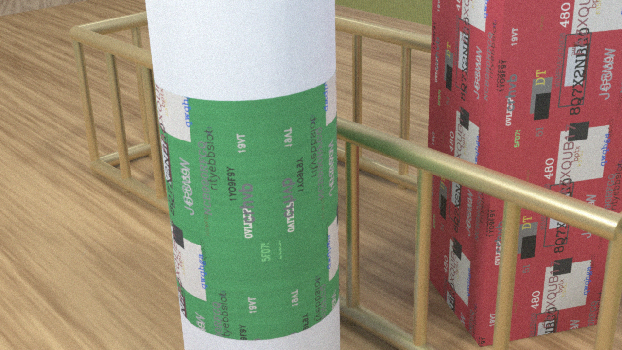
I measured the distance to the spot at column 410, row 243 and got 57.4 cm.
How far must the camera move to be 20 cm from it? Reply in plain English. That comes to 37.4 cm.
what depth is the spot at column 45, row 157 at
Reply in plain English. That's 73.5 cm.
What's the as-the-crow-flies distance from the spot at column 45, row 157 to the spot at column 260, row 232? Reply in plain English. 42.3 cm
